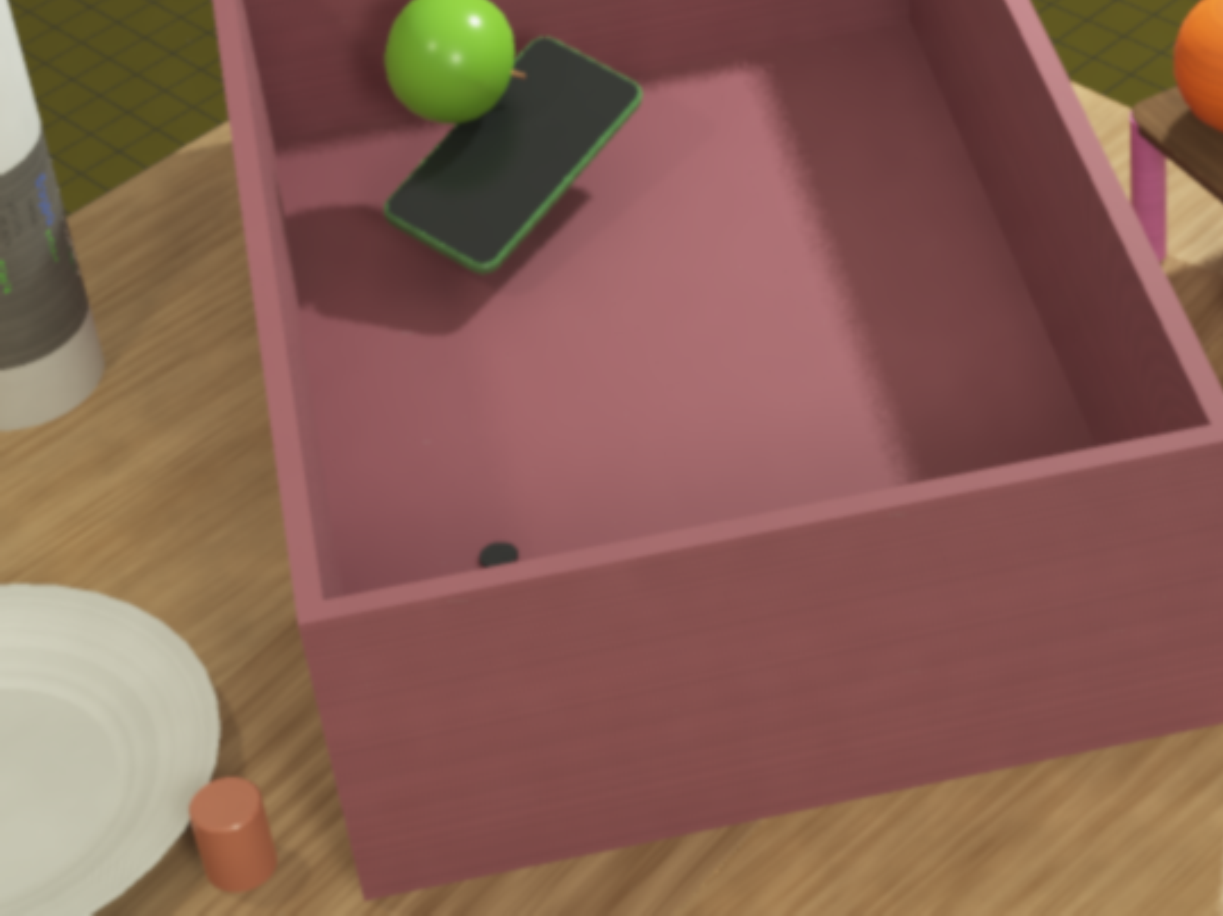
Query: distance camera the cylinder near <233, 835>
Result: 4.7 ft.
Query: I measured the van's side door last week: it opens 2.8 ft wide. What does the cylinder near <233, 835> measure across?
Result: 0.1 ft.
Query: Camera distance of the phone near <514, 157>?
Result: 5.8 ft.
